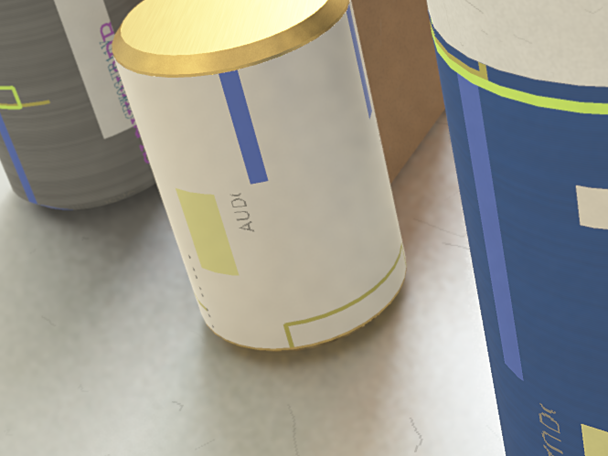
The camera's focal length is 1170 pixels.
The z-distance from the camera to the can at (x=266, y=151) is 345 mm.
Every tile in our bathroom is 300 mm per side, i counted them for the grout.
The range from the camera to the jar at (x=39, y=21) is 450 mm.
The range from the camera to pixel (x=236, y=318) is 384 mm.
